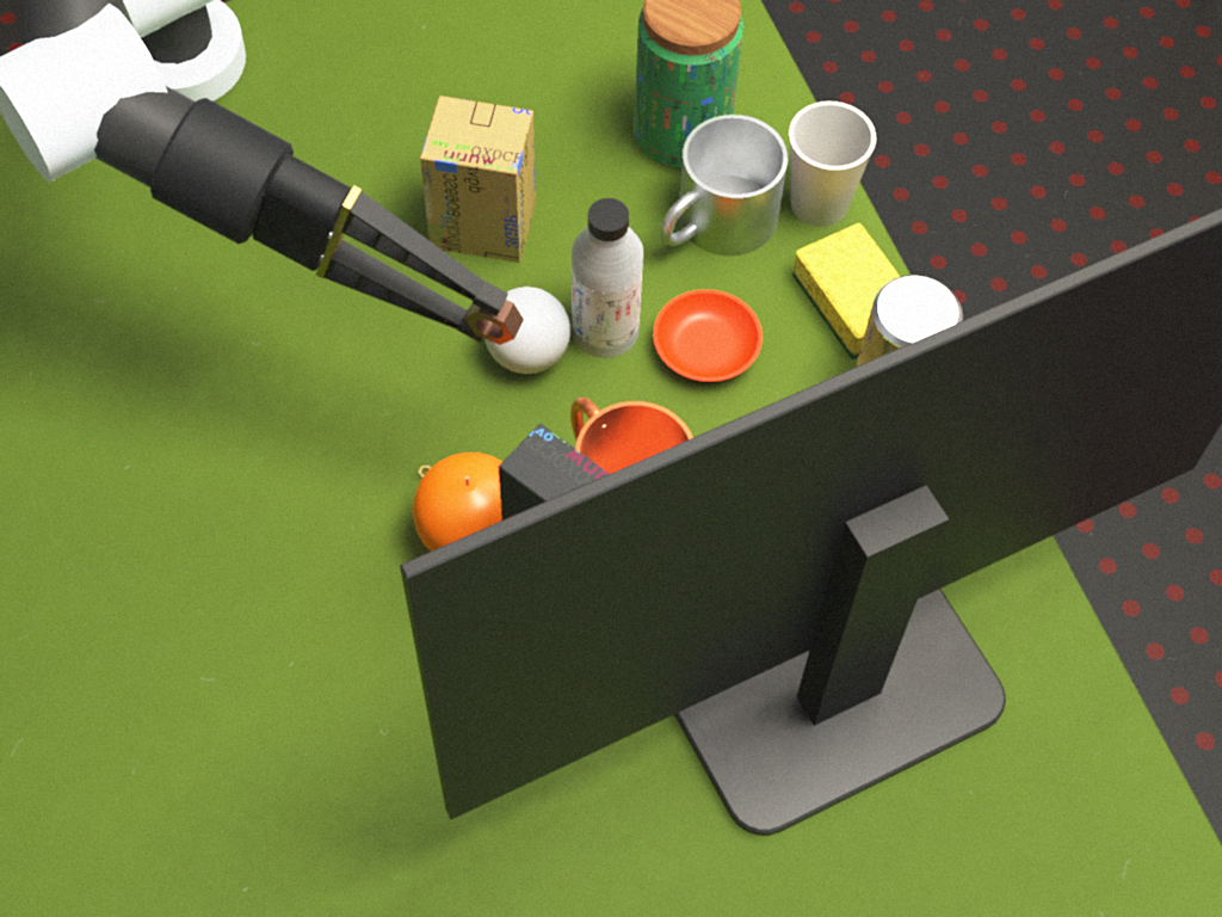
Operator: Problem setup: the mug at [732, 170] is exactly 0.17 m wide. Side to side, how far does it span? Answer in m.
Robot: 0.17 m.
